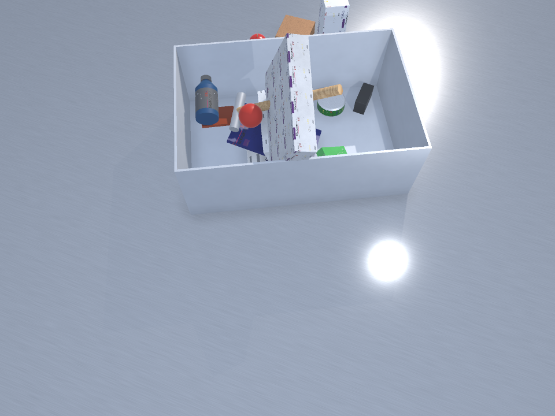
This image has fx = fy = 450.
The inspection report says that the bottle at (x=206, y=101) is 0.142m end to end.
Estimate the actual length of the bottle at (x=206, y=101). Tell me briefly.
0.142m end to end.

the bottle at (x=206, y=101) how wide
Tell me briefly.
0.058m

